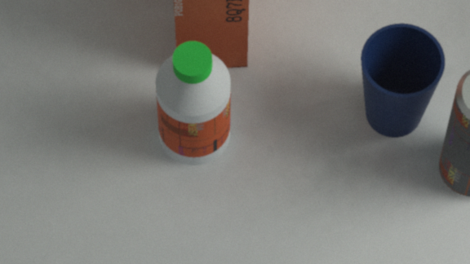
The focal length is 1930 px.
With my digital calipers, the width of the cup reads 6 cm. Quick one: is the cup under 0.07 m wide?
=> Yes
